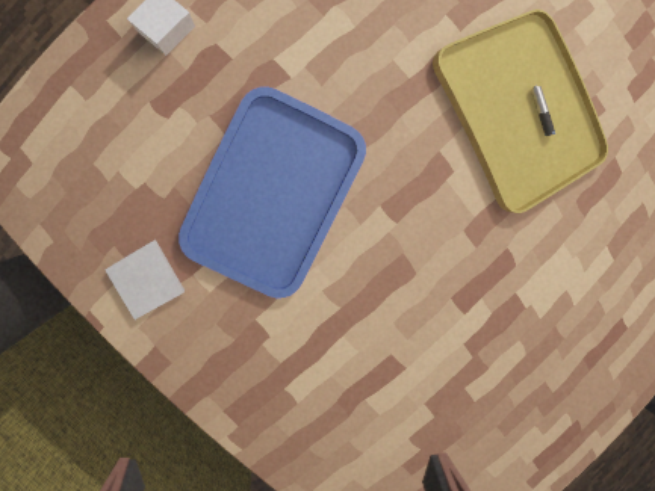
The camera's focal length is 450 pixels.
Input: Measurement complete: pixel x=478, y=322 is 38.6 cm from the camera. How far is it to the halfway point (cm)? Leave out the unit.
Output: 19.3
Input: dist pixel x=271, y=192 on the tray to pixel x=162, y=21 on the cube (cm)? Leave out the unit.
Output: 15.5
